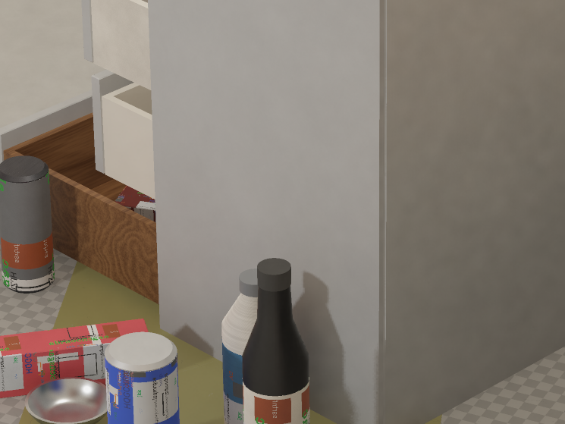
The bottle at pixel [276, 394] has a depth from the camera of 2.8 meters.
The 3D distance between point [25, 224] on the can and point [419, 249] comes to 0.5 meters.
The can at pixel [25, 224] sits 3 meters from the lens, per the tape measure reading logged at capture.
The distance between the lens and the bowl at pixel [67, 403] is 2.9 meters.
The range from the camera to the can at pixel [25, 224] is 3 meters.
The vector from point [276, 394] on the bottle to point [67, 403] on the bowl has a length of 0.3 meters.
